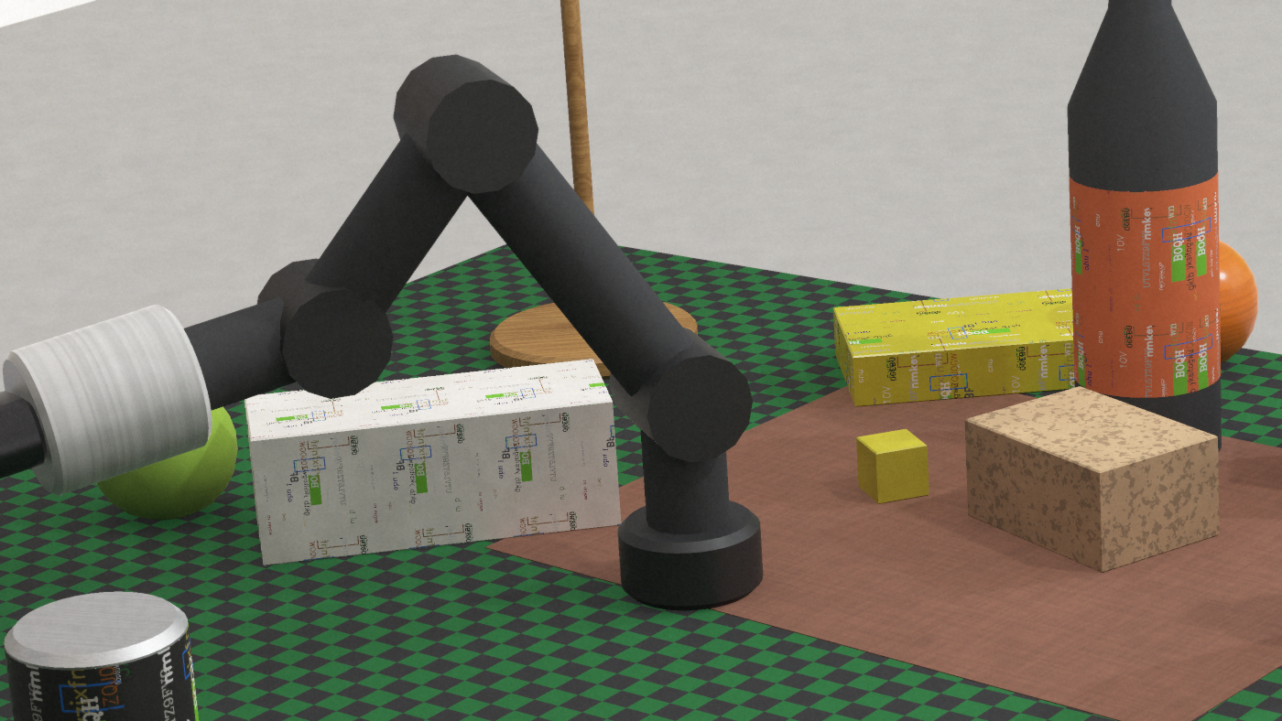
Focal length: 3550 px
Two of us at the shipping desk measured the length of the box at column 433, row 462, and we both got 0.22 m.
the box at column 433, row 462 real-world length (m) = 0.22
